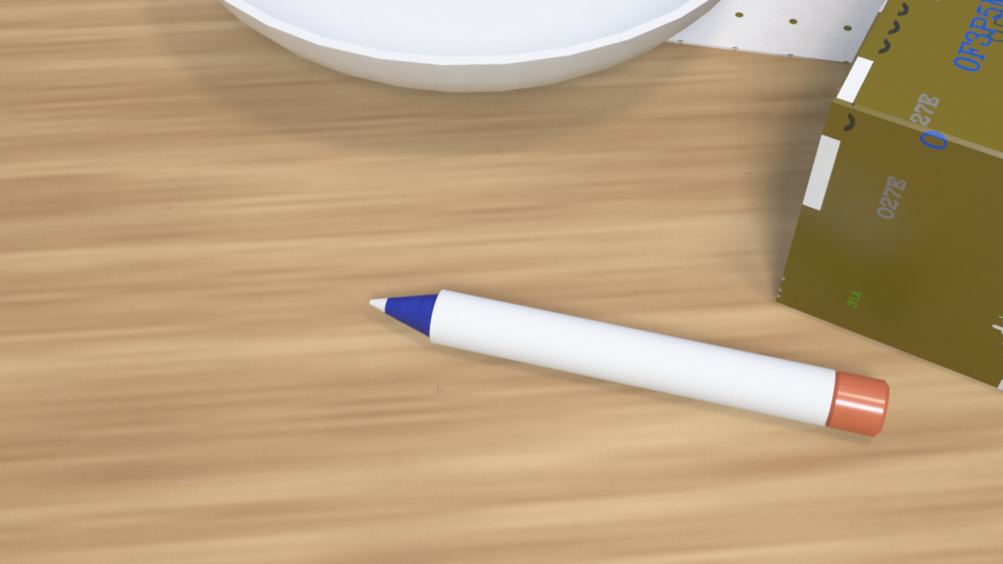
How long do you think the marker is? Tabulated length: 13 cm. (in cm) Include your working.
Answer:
Actual span ~ 13.0 cm (given)
There's nothing to calculate: the length is 13.0 cm.
